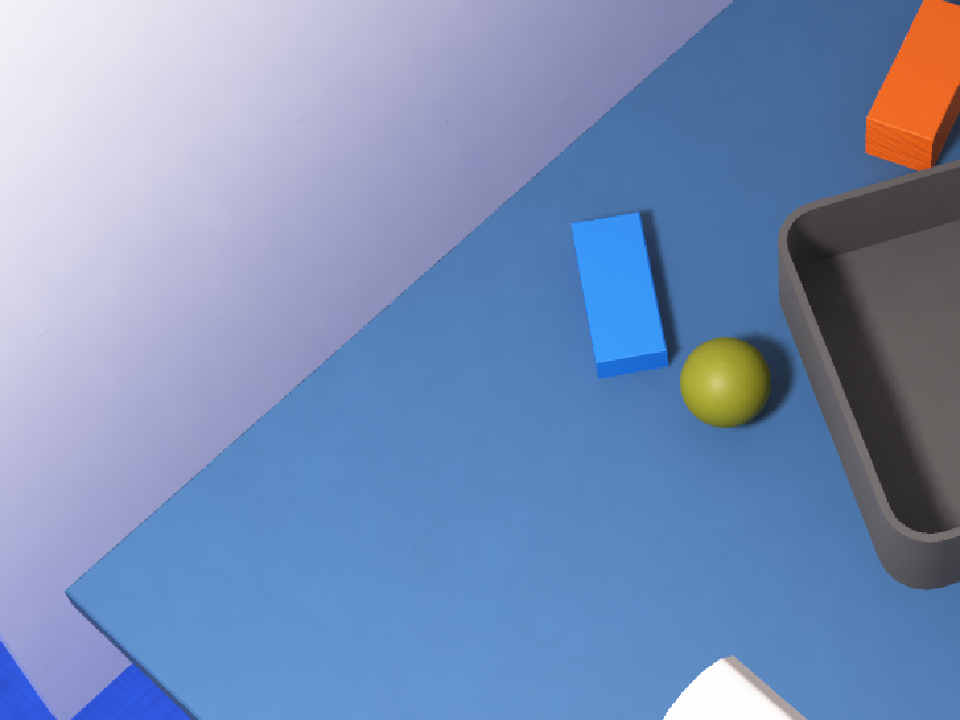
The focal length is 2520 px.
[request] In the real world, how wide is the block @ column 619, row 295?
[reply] 0.05 meters.
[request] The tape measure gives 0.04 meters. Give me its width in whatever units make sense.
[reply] 0.04 meters.
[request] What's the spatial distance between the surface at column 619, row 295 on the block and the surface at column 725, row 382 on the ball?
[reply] 0.1 meters.
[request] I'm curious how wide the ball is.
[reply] 0.05 meters.
